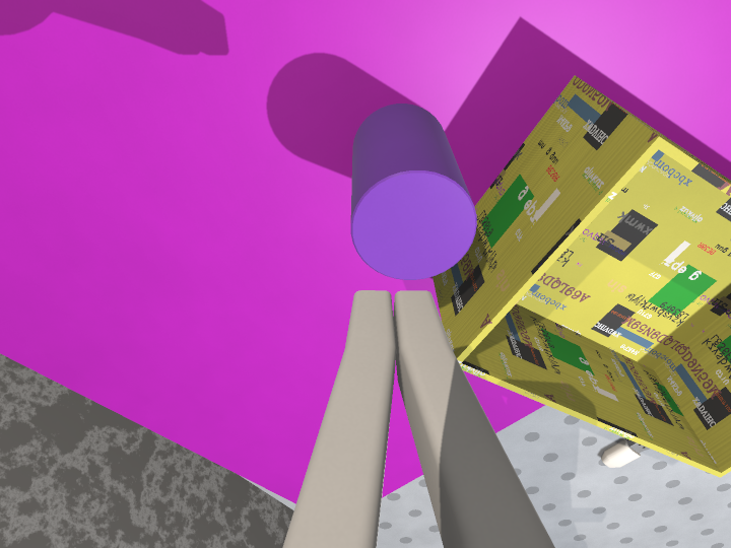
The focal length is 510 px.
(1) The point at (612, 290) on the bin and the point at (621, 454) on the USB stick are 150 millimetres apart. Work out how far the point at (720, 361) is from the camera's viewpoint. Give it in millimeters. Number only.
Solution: 290
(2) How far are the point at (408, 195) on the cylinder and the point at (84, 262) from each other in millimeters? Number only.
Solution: 199
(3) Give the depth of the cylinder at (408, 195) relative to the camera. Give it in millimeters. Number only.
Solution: 173
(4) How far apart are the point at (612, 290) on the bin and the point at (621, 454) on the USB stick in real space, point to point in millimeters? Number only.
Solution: 150
